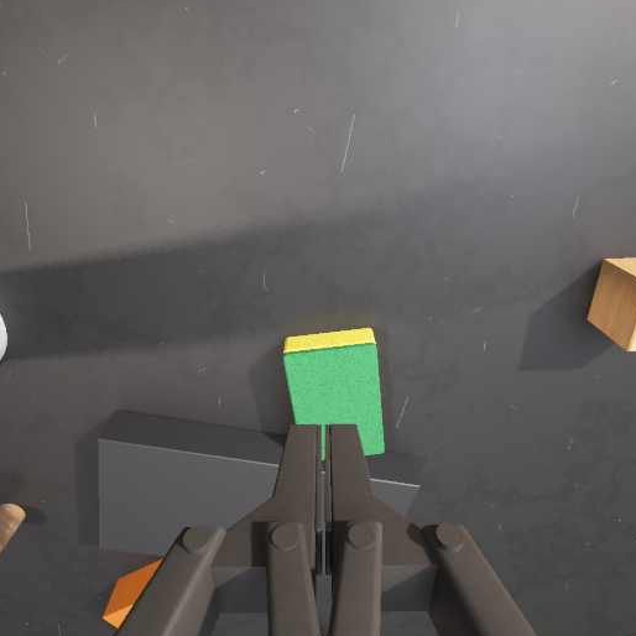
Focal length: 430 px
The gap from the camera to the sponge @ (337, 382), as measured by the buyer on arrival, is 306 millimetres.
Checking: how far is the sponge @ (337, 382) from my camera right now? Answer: 306 millimetres
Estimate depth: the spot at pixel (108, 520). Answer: 359 millimetres
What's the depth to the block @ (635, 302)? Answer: 265 millimetres
